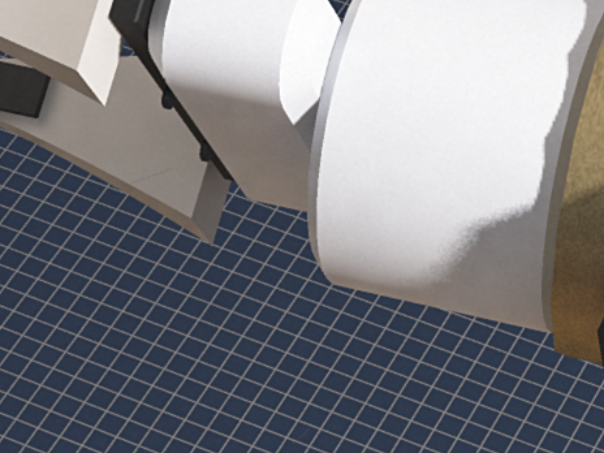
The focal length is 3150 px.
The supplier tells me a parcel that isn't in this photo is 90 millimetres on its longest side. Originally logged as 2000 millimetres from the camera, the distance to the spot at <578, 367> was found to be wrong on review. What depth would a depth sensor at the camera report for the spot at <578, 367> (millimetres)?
1924 millimetres.
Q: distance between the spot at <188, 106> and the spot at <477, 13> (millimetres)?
60 millimetres.
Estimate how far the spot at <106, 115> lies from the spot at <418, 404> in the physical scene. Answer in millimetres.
1225 millimetres.
